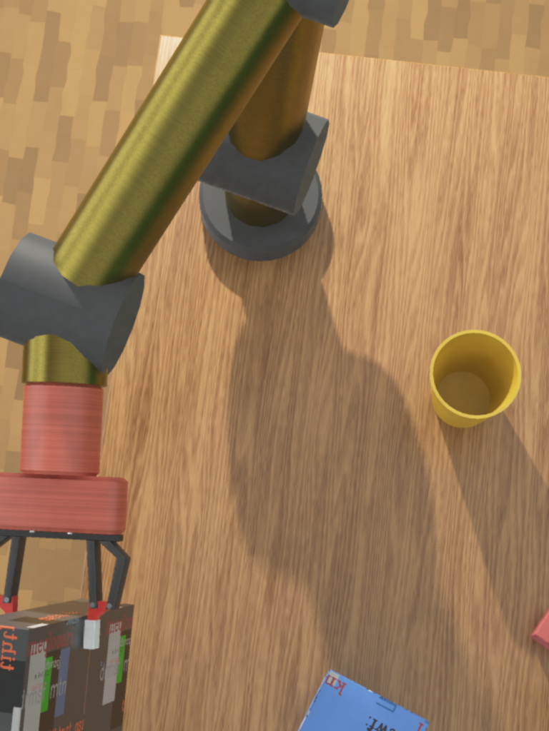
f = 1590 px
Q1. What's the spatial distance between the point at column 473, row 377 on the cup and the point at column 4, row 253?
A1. approximately 3.6 ft

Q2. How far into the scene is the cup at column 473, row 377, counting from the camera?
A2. approximately 5.3 ft

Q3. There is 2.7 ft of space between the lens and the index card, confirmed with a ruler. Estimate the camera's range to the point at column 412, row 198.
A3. approximately 5.4 ft

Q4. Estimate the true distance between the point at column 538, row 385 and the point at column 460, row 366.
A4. approximately 0.3 ft

